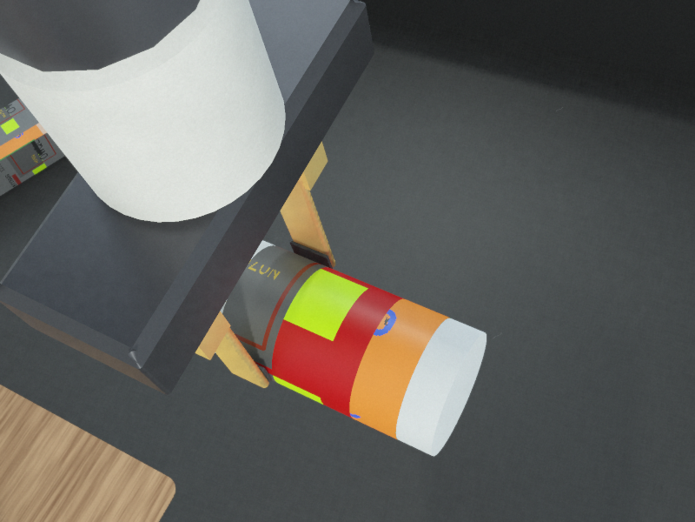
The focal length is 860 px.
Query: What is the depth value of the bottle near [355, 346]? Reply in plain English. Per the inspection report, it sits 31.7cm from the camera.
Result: The camera sees the bottle near [355, 346] at a depth of 31.7cm.
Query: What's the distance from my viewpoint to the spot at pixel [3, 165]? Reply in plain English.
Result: The depth of the spot at pixel [3, 165] is 63.7cm.
